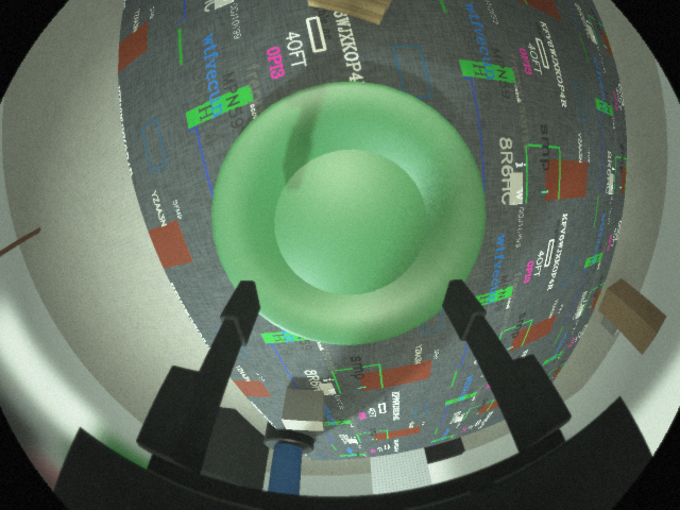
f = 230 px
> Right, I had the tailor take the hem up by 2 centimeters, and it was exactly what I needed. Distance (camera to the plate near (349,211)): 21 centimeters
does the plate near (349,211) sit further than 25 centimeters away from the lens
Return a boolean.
false
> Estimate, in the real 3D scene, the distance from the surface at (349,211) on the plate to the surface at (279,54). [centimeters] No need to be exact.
17
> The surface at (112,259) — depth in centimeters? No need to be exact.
135
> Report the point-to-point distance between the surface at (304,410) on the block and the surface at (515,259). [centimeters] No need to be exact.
37
